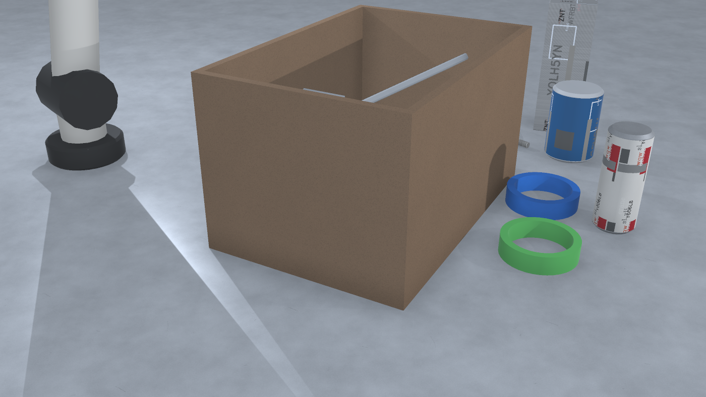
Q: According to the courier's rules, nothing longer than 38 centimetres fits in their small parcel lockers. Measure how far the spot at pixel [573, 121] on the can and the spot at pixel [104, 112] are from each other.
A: I'd say 69.1 centimetres.
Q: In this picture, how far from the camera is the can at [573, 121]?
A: Maybe 105.4 centimetres.
